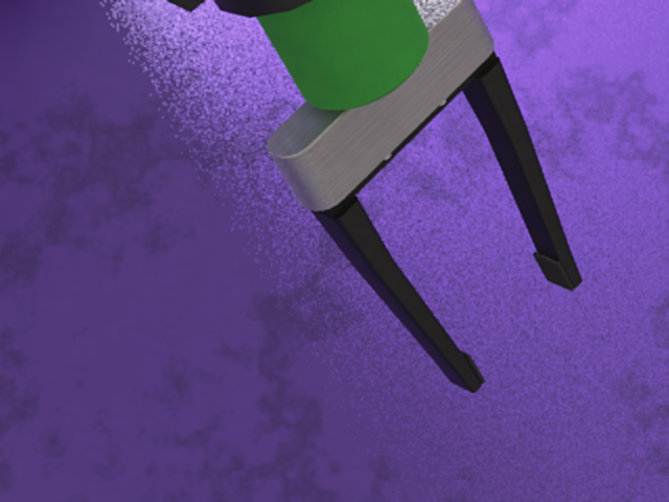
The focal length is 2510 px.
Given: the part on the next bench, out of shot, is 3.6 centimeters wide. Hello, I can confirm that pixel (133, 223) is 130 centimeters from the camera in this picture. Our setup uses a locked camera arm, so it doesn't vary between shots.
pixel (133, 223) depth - 130 centimeters
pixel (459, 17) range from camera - 89.5 centimeters
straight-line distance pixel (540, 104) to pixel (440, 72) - 42.6 centimeters
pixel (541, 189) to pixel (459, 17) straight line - 8.7 centimeters
